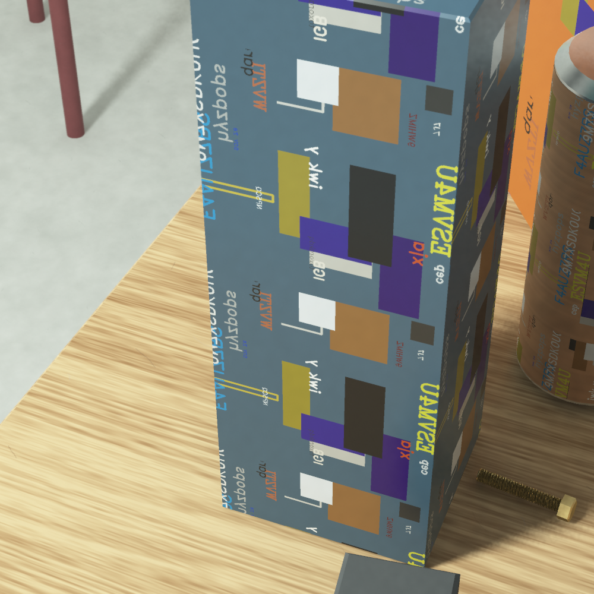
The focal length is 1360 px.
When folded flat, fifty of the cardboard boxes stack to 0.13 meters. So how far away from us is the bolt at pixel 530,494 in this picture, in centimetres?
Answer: 46.1 centimetres
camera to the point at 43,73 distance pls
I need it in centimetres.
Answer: 225.9 centimetres
